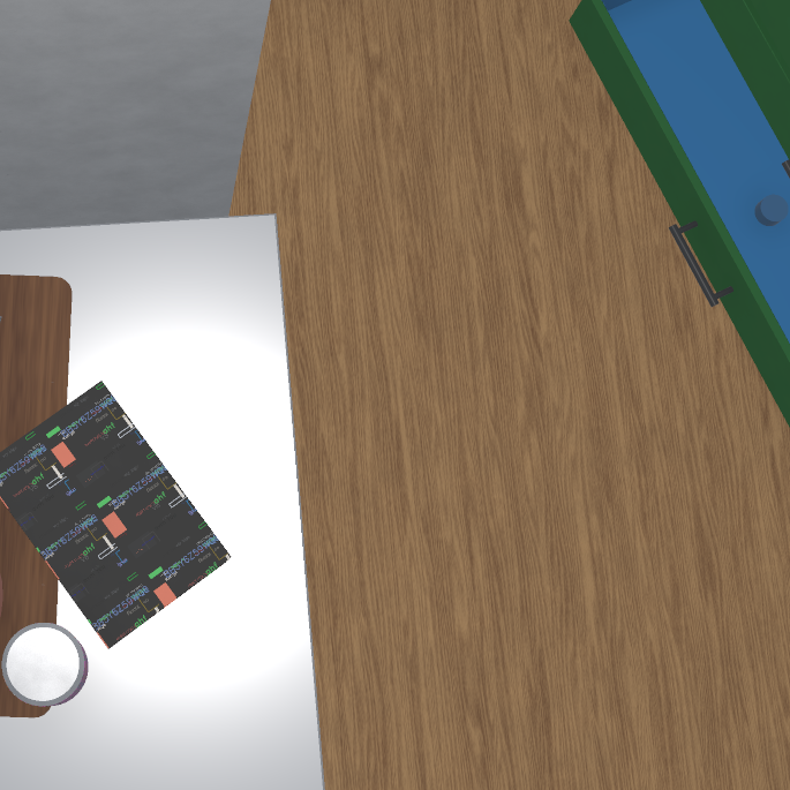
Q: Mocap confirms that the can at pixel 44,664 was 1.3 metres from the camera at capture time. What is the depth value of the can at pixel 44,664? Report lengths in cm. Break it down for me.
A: Depth = 130.0 cm, as given
Answer: 130.0 cm
